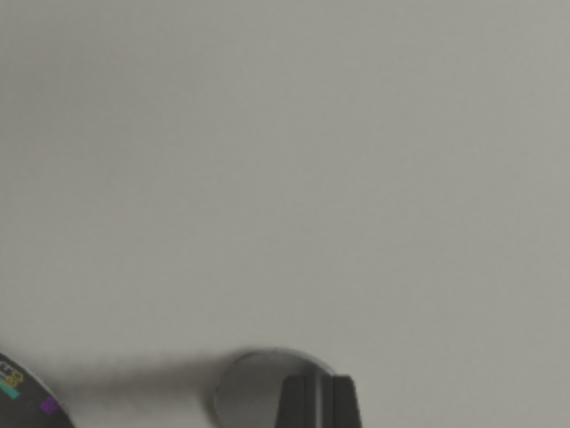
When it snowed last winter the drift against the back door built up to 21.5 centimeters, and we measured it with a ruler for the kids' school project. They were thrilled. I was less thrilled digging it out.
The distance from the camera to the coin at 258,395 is 10.2 centimeters.
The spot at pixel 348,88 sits 8.7 centimeters from the camera.
